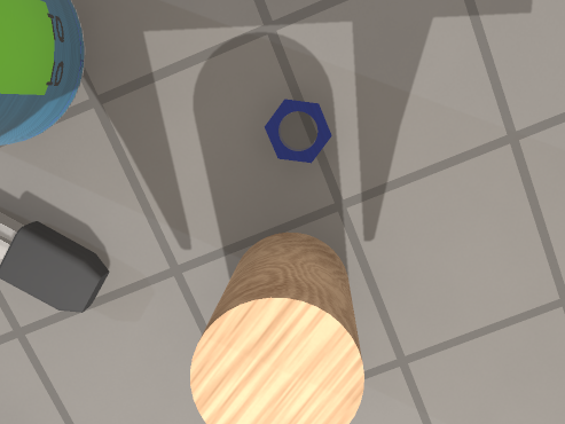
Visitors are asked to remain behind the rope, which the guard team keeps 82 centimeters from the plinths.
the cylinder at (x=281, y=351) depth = 12 centimeters
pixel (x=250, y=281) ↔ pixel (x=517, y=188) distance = 9 centimeters
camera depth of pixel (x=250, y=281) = 13 centimeters
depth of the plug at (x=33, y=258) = 17 centimeters
